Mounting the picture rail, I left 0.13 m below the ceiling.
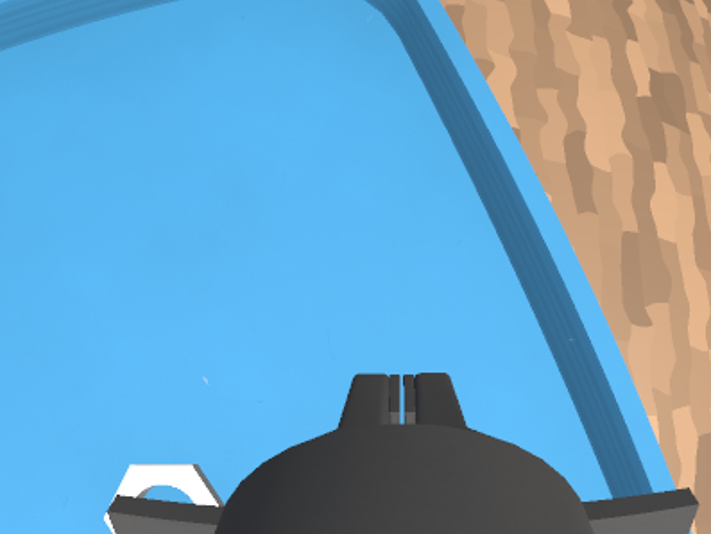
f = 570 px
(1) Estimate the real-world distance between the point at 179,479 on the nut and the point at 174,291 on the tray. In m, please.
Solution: Roughly 0.051 m.
